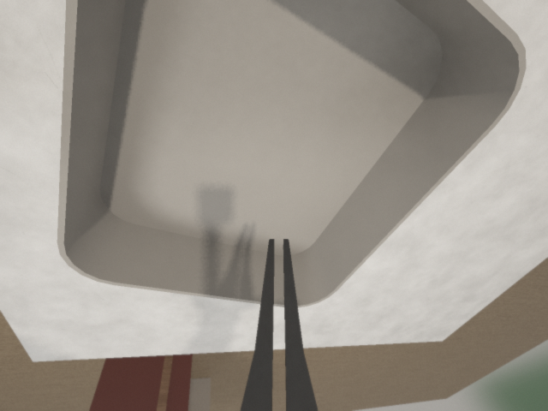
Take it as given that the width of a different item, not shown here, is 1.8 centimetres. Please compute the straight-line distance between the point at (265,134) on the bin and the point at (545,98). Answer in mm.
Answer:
~317 millimetres
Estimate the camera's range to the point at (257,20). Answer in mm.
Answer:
It's roughly 206 millimetres from the lens.
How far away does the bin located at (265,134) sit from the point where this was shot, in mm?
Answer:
Approximately 265 millimetres.
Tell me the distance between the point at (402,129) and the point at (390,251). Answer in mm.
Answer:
About 215 millimetres, straight-line.
